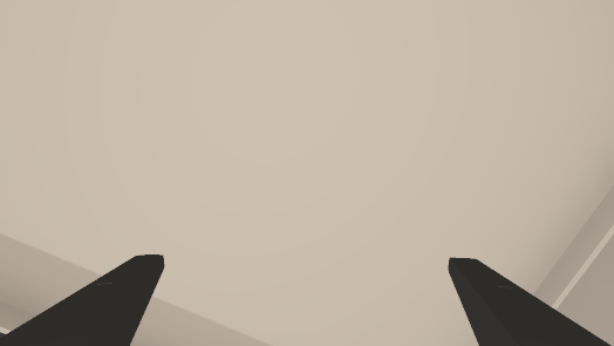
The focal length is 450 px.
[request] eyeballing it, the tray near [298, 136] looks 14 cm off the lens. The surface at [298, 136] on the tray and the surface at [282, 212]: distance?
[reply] approx 3 cm
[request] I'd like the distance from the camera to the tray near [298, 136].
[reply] Its depth is about 16.3 cm.
